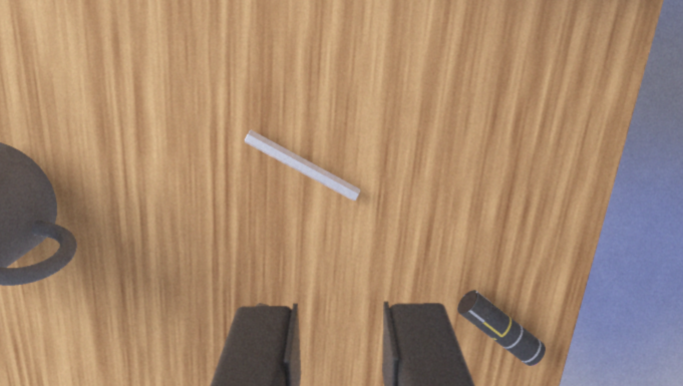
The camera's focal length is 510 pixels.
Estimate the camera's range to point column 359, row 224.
36.2 cm.
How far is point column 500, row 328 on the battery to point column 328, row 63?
22 cm.
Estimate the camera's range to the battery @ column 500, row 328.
36.3 cm.
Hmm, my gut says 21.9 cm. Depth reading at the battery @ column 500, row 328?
36.3 cm.
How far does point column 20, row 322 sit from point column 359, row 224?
27.5 cm.
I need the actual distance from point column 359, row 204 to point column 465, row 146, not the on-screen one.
8.2 cm.
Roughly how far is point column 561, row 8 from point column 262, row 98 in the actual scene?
19.4 cm.
